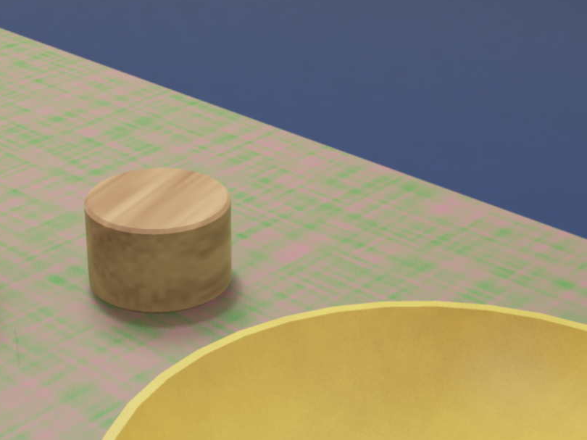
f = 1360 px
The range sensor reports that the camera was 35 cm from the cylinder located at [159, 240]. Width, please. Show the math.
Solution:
Distance from the camera = 35.0 cm (as stated)
Edges: (86, 241), (230, 239)
Apparent size = sqrt((230 - 86)^2 + (241 - 239)^2) = 144 px
Physical size = distance from the camera * apparent size / focal length = 35.0 * 144 / 1360 = 3.7 cm
